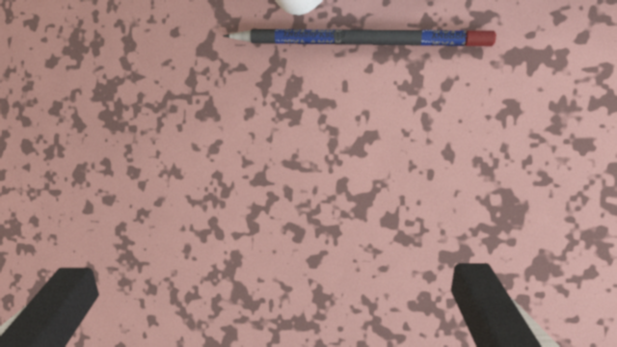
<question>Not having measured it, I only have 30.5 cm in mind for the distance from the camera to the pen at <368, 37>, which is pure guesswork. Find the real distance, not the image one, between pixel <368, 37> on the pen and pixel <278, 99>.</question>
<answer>Approximately 6 cm.</answer>
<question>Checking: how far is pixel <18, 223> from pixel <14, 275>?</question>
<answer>The distance is about 3.4 cm.</answer>
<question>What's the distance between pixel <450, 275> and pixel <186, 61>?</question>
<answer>Looks like 19.1 cm.</answer>
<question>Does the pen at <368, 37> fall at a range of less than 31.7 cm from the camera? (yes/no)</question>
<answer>yes</answer>
